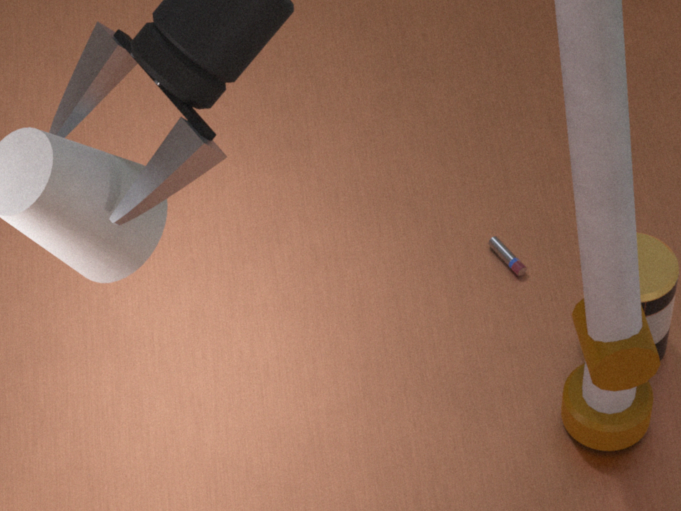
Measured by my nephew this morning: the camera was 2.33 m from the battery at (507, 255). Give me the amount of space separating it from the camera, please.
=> 2.33 m
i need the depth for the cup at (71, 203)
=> 1.72 m
